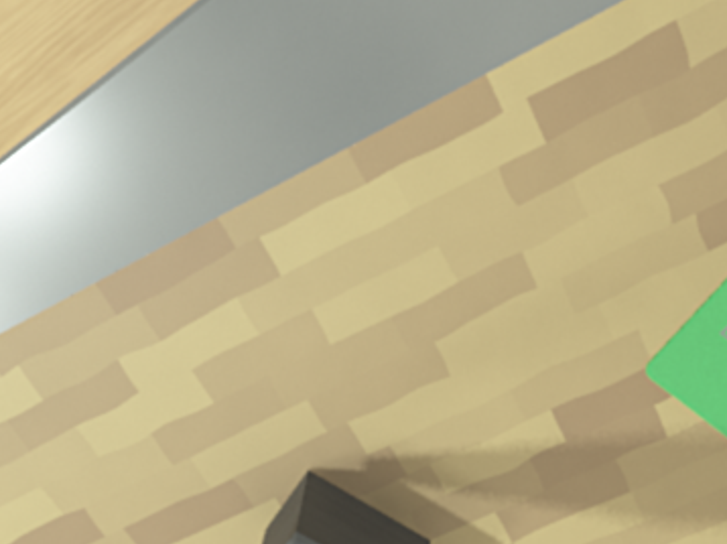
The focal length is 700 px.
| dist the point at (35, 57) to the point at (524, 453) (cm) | 98 |
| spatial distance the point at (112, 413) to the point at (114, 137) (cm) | 7 |
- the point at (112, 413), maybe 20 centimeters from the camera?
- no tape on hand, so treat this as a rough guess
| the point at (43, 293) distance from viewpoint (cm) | 18 |
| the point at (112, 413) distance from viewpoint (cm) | 19 |
